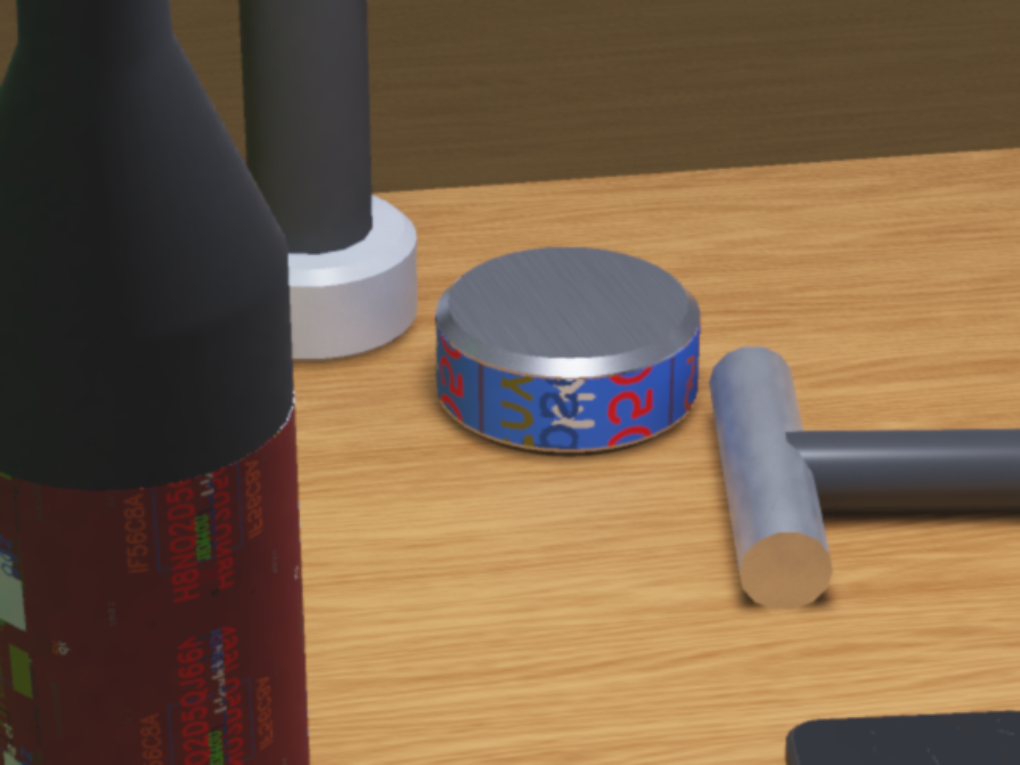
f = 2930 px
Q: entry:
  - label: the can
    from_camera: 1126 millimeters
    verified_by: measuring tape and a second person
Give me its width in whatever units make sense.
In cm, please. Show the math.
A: Distance ≈ 112.6 cm (given)
Opposite edges: (435, 351), (698, 351)
Size in pixels = 698 − 435 = 263 px
Real size = distance × size in pixels ÷ focal length = 112.6 × 263 ÷ 2930 = 10.1 cm
